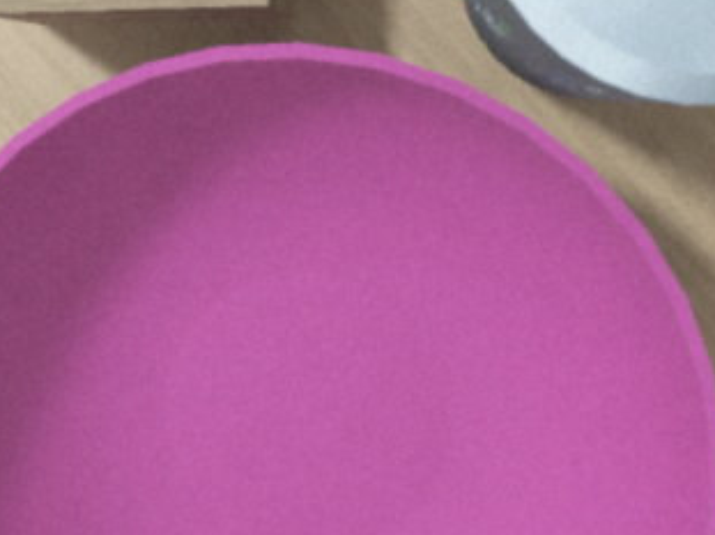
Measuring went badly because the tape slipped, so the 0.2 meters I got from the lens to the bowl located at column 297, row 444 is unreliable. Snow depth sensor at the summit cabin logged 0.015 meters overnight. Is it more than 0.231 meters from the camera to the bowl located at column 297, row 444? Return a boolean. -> True
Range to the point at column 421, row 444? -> Roughly 0.272 meters.
